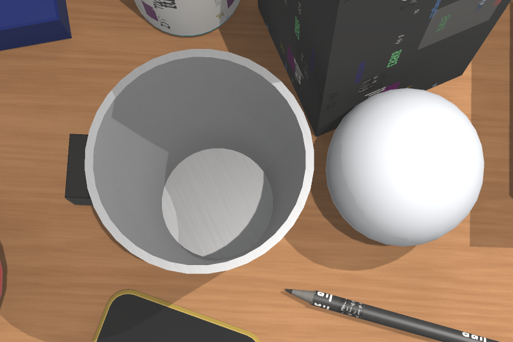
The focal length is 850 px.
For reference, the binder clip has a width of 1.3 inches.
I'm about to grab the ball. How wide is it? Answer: 2.5 inches
